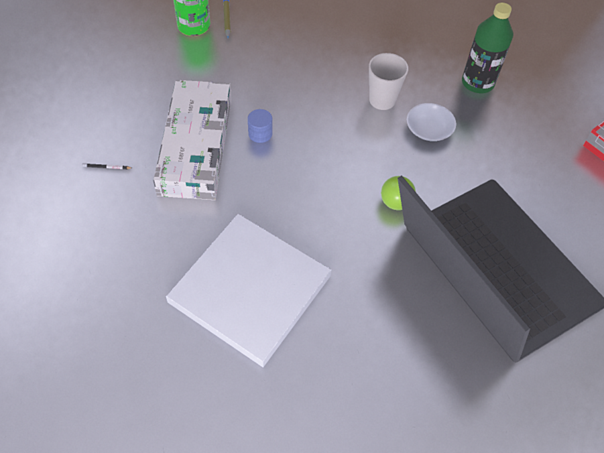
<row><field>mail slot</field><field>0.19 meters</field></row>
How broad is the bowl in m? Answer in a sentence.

The width of the bowl is 0.09 meters.

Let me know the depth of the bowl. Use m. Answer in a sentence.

The bowl is at a depth of 1.42 meters.

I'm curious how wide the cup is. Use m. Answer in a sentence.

The span of the cup from edge to edge is 0.07 meters.

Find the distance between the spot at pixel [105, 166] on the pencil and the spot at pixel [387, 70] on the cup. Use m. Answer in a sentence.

Taking depth into account, the spot at pixel [105, 166] on the pencil and the spot at pixel [387, 70] on the cup are 0.59 meters apart.

